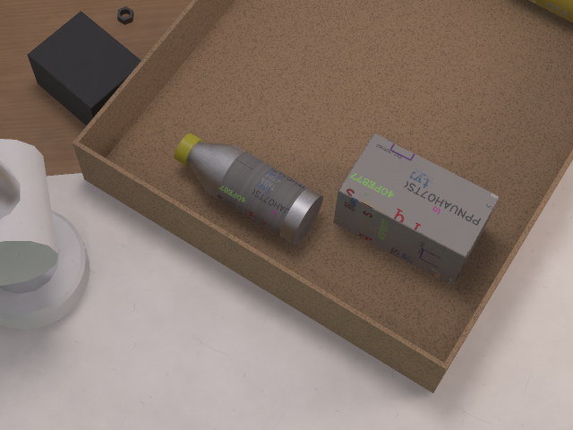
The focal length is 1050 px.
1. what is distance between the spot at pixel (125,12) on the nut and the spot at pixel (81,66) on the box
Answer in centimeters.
12 centimeters
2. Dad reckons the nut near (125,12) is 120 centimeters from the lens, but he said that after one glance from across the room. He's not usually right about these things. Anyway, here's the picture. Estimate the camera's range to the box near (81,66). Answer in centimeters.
Roughly 103.5 centimeters from the viewpoint.
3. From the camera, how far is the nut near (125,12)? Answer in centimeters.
Approximately 112.7 centimeters.
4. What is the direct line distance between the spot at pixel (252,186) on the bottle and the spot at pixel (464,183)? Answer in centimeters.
19.8 centimeters or so.
